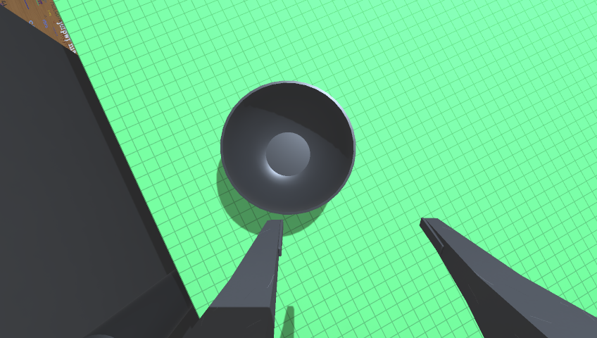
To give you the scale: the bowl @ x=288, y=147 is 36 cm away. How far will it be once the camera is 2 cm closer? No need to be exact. 34 cm
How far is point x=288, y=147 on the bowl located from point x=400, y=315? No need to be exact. about 30 cm
